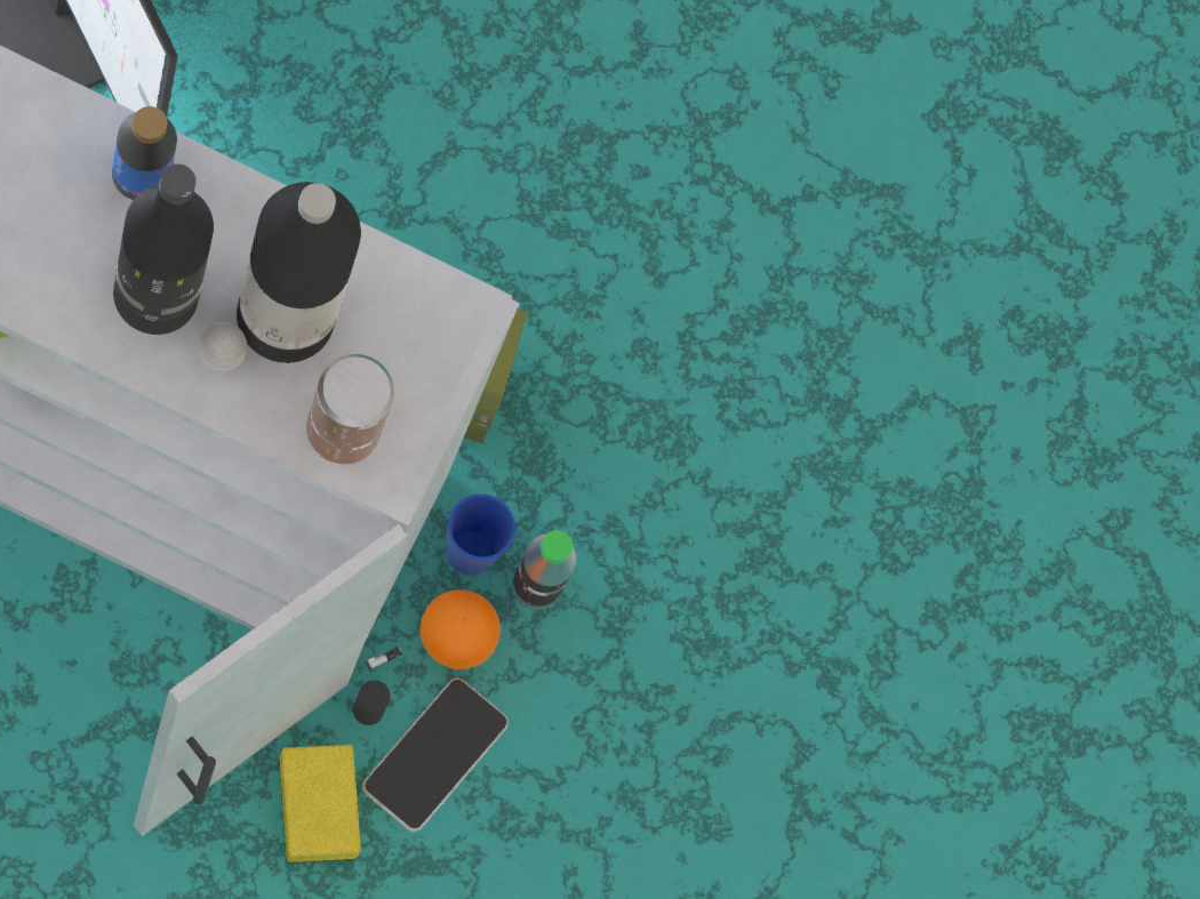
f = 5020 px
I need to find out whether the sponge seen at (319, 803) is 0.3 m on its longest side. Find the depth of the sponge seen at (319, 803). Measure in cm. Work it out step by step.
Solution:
True span ≈ 11.3 cm
Endpoints: (315, 745), (323, 861)
Span in the image = √((323 - 315)² + (861 - 745)²) = 116 px
Depth = focal length × true span / span in the image = 5020 × 11.3 / 116 = 489.0 cm
